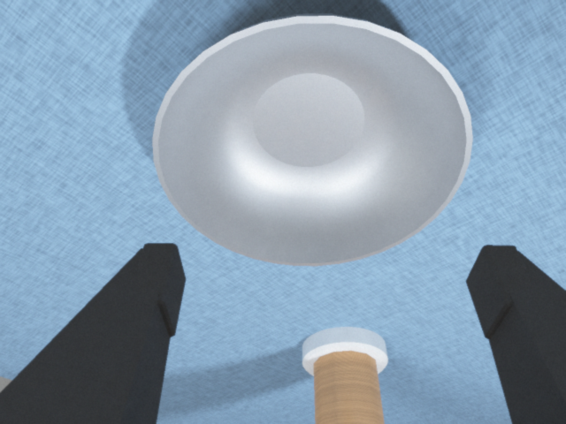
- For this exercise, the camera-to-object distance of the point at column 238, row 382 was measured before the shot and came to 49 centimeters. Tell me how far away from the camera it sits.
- 49 centimeters
